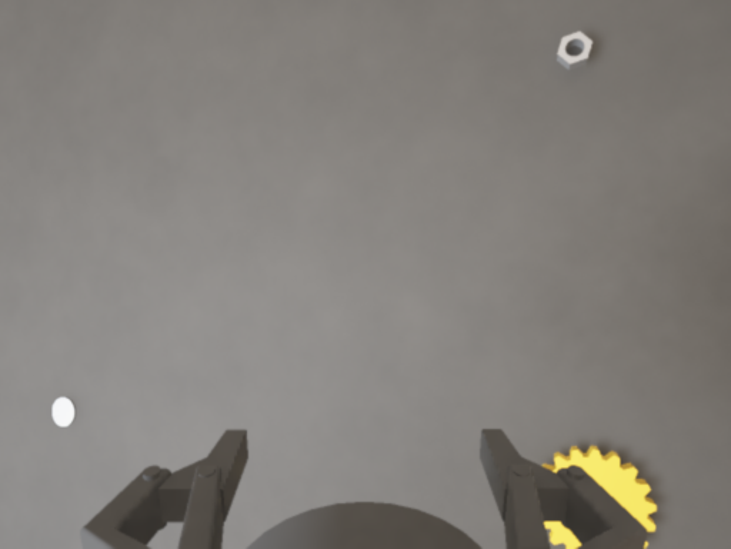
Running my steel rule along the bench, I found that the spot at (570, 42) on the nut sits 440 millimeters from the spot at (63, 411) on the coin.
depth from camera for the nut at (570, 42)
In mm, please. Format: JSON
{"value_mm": 284}
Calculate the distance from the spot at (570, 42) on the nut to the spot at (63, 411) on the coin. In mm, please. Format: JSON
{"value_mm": 440}
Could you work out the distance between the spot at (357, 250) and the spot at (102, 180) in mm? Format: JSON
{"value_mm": 222}
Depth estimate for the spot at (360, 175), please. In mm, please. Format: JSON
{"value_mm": 327}
